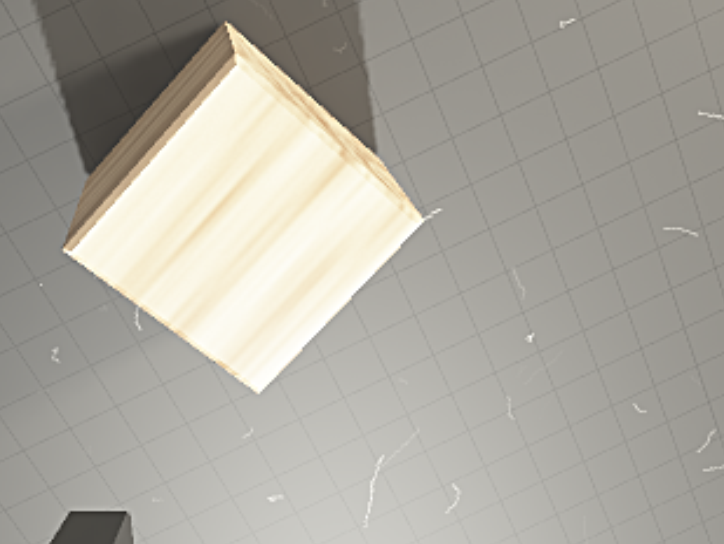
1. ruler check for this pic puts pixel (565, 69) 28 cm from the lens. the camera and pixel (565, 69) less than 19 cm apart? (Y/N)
N
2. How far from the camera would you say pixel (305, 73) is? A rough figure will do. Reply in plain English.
27 cm from the camera.
